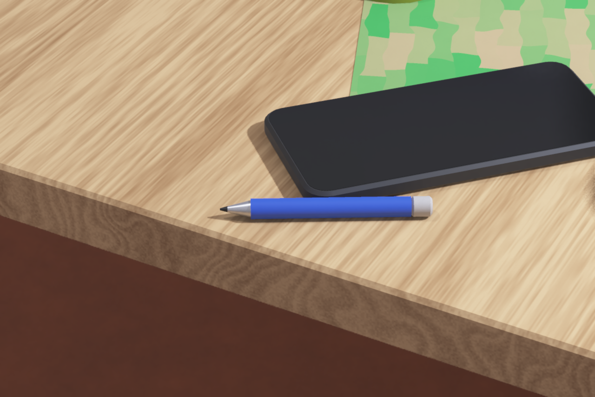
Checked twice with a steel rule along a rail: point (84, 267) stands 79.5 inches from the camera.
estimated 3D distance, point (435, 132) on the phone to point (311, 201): 3.1 inches
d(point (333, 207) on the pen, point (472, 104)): 4 inches
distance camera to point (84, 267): 79.5 inches
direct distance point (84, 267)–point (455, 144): 49.6 inches
